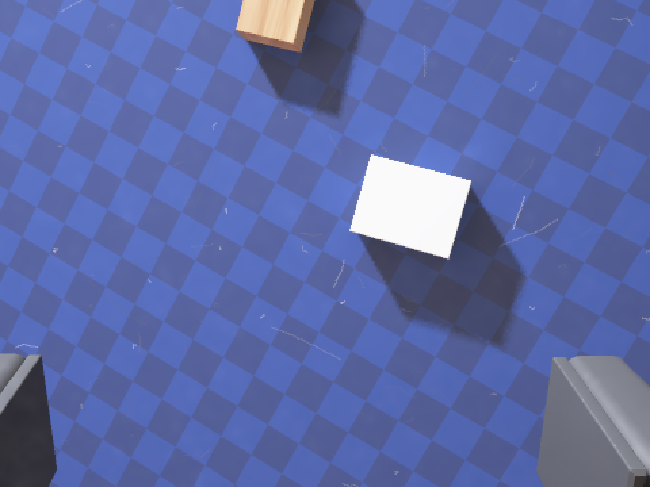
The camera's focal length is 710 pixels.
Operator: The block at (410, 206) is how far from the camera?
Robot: About 40.2 centimeters.
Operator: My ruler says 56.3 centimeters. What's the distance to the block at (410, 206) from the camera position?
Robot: 56.3 centimeters.
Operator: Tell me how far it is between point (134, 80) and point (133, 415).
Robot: About 30.8 centimeters.
